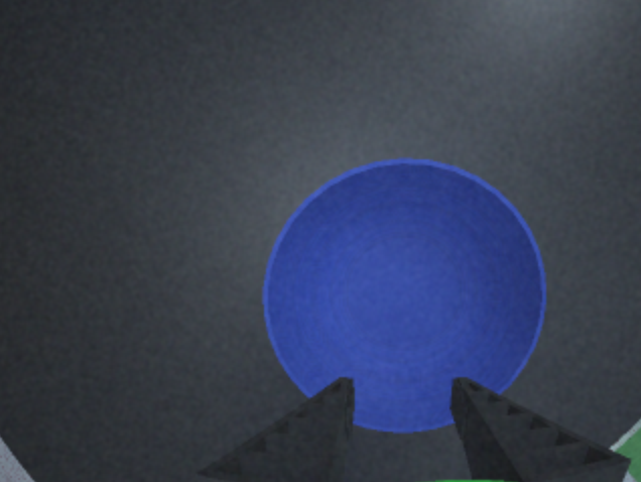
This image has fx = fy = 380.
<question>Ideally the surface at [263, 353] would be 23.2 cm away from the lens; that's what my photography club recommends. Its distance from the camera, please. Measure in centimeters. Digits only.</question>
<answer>27.4</answer>
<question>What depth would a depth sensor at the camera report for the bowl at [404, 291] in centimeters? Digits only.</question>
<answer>24.8</answer>
